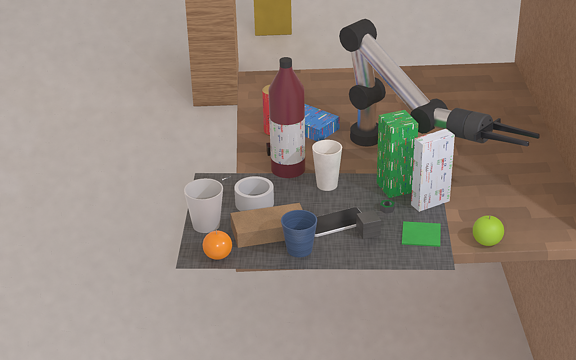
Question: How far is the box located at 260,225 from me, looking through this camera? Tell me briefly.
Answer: Roughly 2.43 m.

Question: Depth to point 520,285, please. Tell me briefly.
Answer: Roughly 3.22 m.

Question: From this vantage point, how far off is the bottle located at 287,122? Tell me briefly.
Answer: I'd estimate 2.58 m.

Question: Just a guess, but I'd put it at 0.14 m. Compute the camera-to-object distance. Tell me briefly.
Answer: 2.58 m from the camera.

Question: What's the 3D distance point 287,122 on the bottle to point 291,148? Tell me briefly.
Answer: roughly 0.08 m

